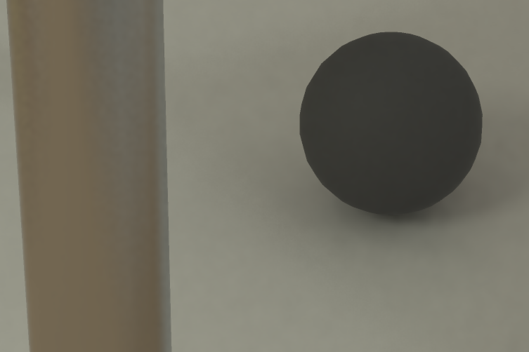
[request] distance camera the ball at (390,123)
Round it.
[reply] 45 cm
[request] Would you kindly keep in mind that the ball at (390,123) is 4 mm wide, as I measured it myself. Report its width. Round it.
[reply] I think there's been a mix-up: it looks like 4 cm, not 4 mm.
